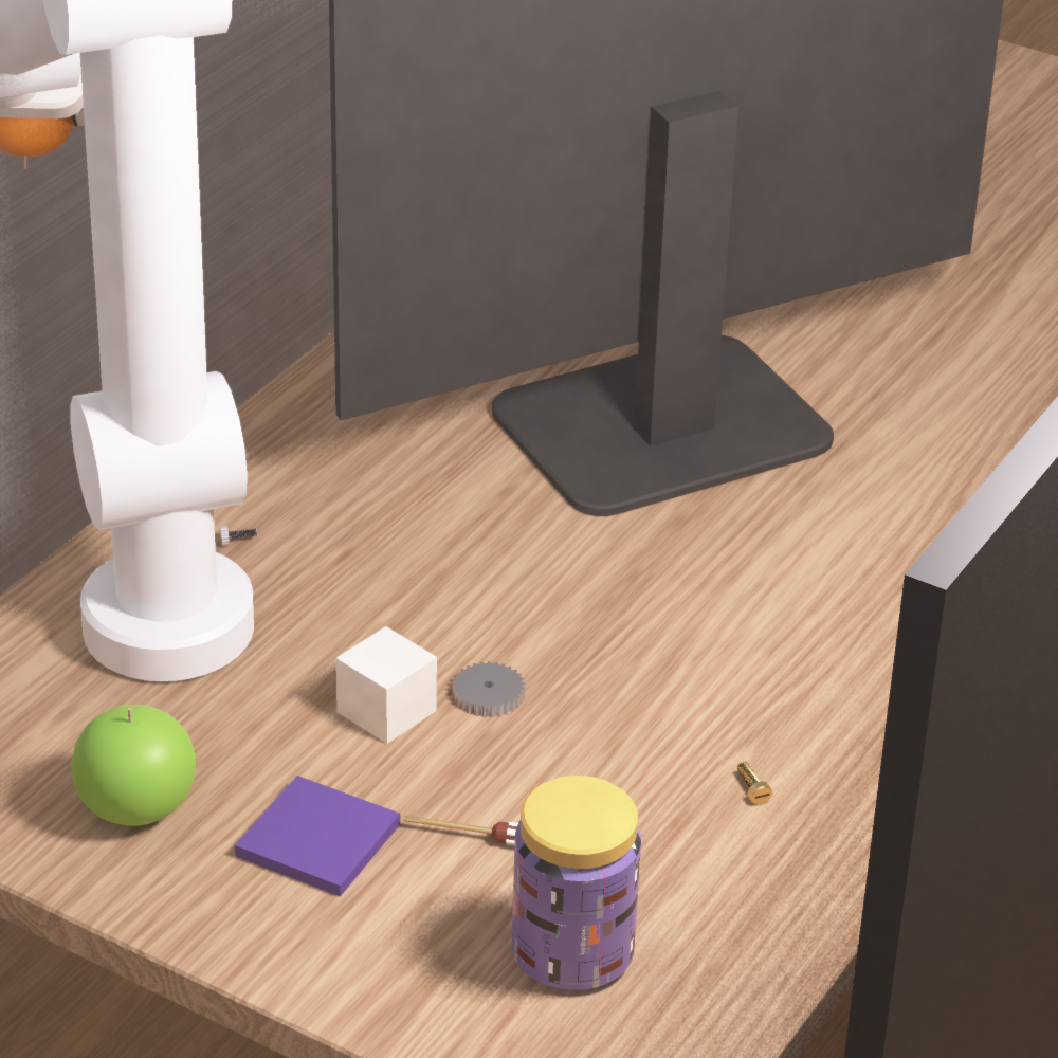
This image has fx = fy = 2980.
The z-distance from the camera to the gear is 1.97 m.
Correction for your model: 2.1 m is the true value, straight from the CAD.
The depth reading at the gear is 2.1 m.
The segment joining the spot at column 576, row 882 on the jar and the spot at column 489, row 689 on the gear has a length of 0.31 m.
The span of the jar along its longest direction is 0.14 m.
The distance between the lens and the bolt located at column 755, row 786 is 2.01 m.
